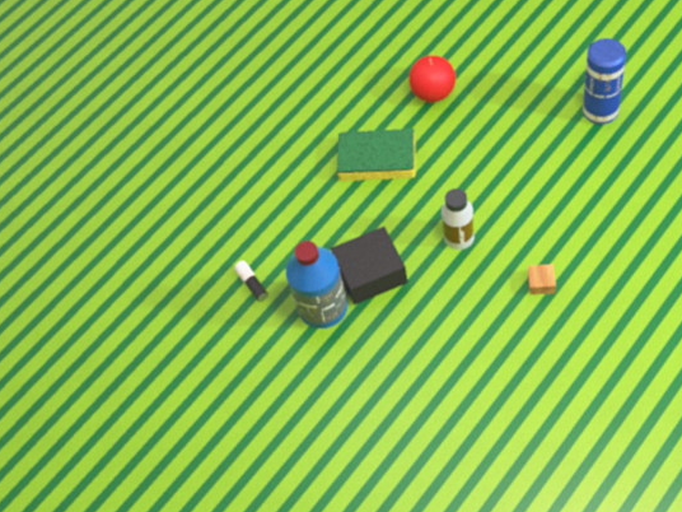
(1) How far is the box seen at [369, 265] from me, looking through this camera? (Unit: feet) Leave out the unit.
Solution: 4.9
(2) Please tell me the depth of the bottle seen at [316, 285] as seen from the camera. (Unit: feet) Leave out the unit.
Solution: 4.6
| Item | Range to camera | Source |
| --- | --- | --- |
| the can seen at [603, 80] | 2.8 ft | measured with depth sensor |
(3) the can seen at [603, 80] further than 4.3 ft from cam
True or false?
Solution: False.
